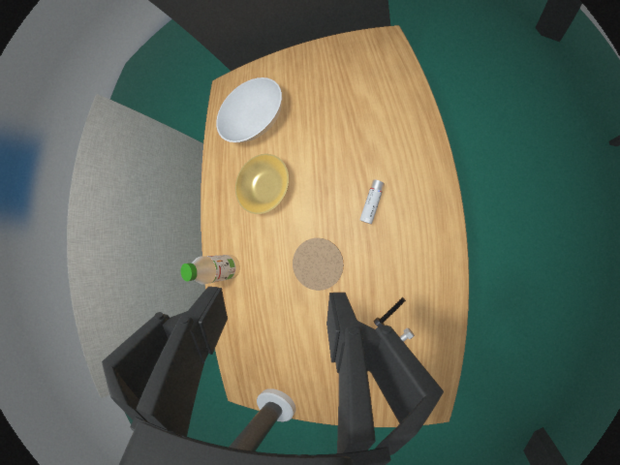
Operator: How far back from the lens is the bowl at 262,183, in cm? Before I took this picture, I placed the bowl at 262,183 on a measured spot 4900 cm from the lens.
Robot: About 41.9 cm, going by the photo. Is 4900 cm a typo?
